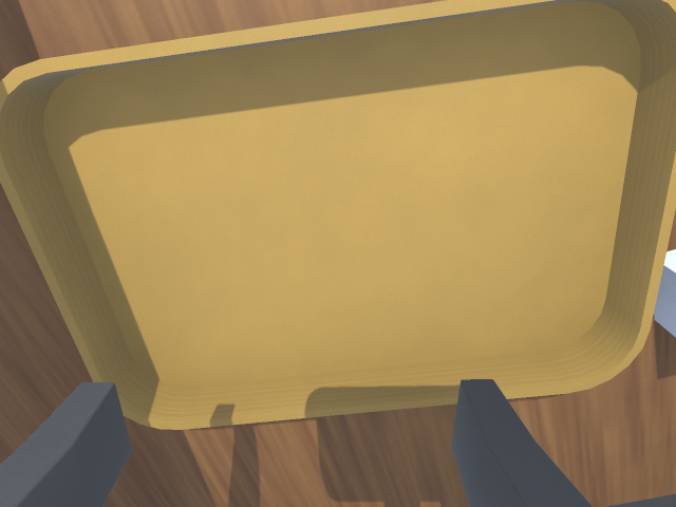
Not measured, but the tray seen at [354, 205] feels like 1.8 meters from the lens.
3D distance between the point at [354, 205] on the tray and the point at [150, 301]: 0.09 meters
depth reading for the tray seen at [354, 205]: 0.16 meters
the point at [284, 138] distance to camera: 0.15 meters
